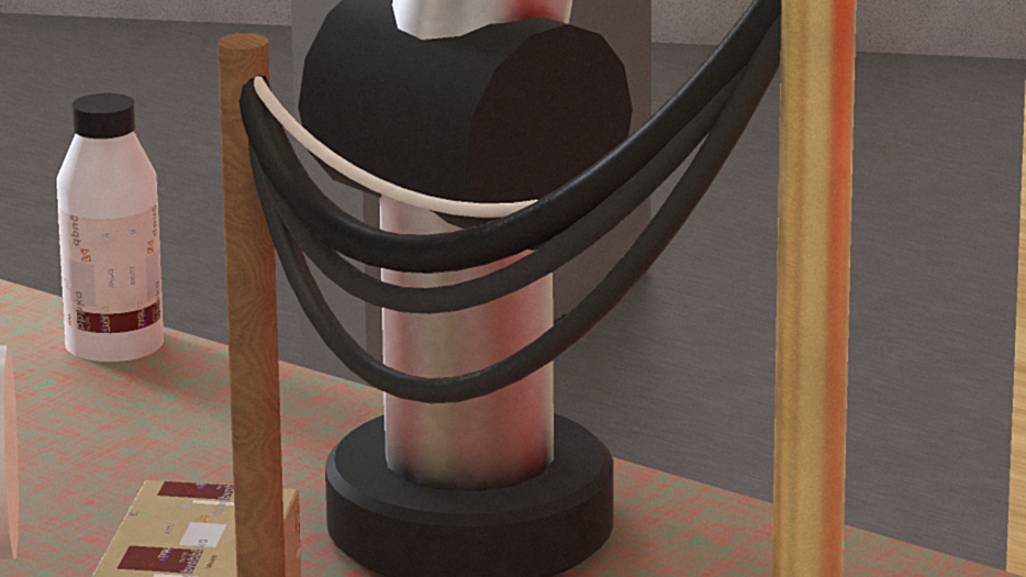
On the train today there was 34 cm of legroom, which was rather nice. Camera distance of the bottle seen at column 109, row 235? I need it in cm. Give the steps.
Actual size ≈ 13.1 cm
Endpoints: (102, 93), (115, 361)
Size in the image = sqrt((115 - 102)^2 + (361 - 93)^2) = 268 px
Focal length ≈ 3740 px
Depth = focal length * actual size / size in the image = 3740 * 13.1 / 268 = 182.8 cm
